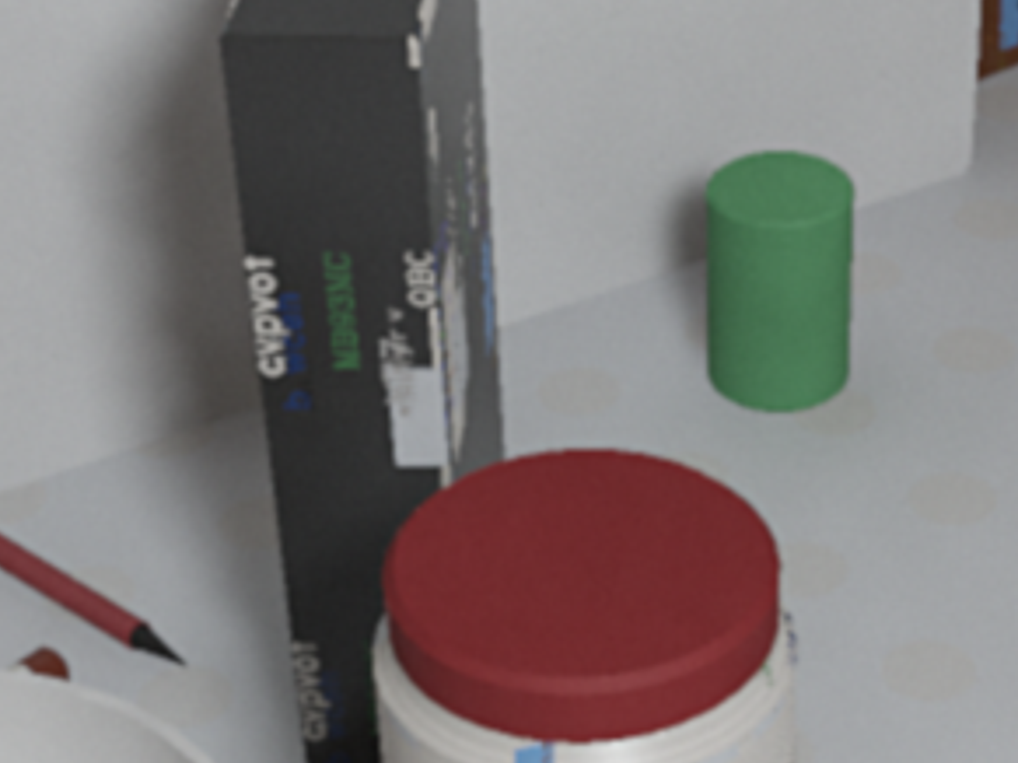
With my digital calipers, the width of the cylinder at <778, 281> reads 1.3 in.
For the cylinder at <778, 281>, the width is 1.3 in.
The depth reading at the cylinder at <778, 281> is 26.6 in.
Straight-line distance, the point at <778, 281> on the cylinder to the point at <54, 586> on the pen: 6.9 in.
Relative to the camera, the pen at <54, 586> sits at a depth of 25.3 in.
